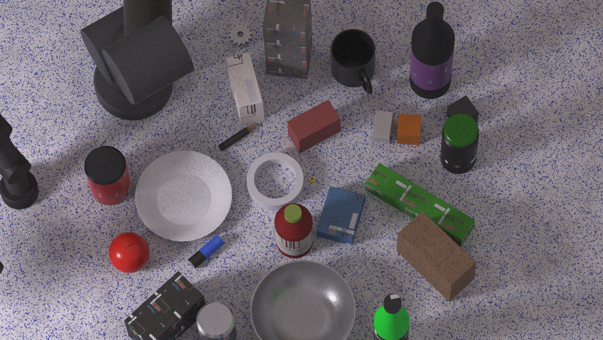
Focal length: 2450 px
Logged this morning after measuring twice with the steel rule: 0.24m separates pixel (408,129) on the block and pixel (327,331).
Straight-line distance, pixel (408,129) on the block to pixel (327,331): 0.24m.
